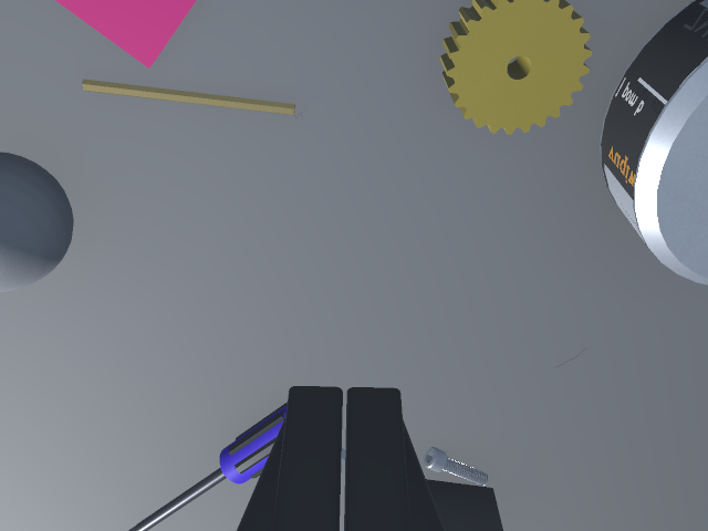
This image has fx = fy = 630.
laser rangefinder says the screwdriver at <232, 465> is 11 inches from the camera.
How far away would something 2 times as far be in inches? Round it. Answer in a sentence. It works out to 22 inches.
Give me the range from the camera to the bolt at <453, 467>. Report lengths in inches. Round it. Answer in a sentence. The z-distance from the camera to the bolt at <453, 467> is 12 inches.
